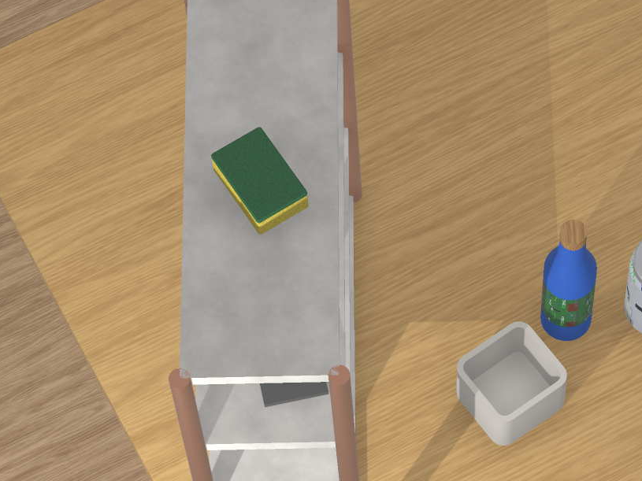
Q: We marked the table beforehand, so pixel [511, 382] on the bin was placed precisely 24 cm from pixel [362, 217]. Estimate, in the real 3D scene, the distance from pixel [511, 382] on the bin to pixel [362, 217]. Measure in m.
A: 0.24 m.
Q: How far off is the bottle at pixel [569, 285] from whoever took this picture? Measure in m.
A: 2.65 m.
